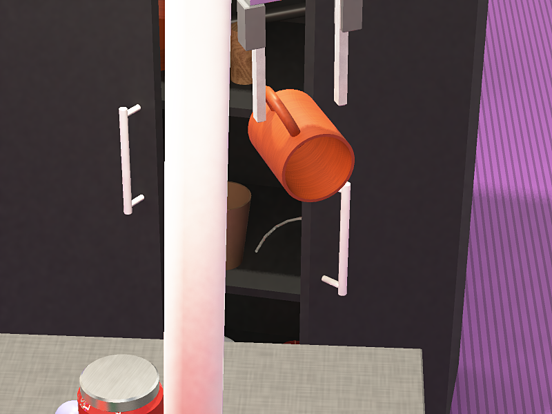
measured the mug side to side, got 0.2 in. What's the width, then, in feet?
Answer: That 0.2 in doesn't fit this picture. I'd estimate 0.2ft.
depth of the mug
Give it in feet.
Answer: 4.8ft
